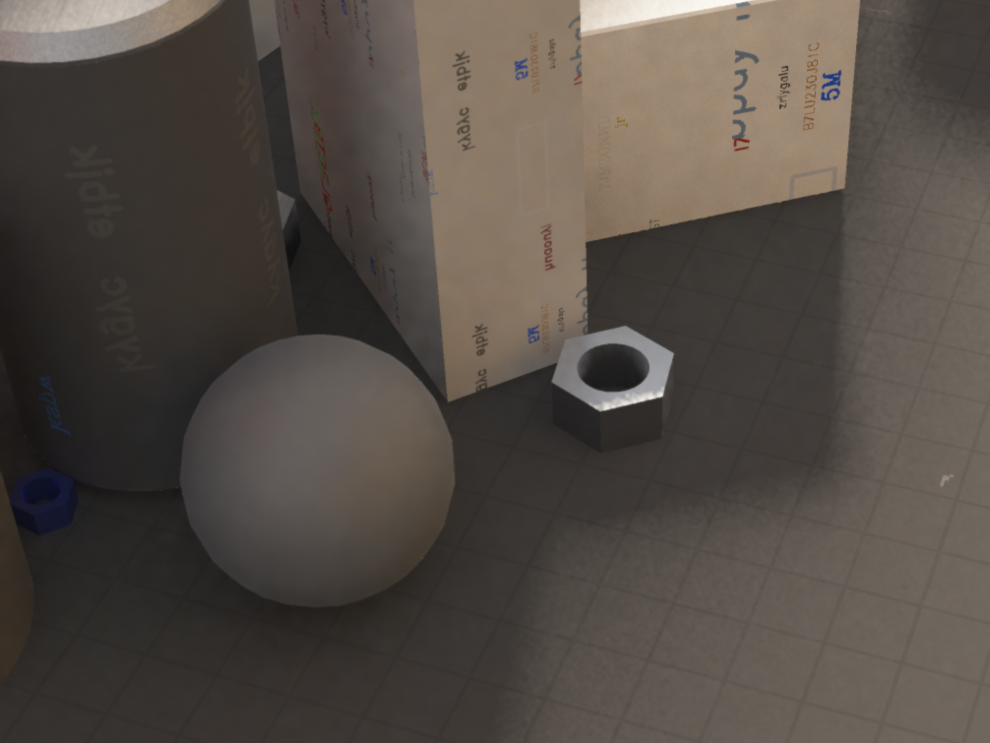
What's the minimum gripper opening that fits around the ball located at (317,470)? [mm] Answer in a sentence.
That'd be about 55 mm.
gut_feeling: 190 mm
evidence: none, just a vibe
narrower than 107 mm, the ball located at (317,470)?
Yes.
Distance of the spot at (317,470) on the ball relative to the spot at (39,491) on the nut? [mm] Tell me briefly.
About 93 mm.
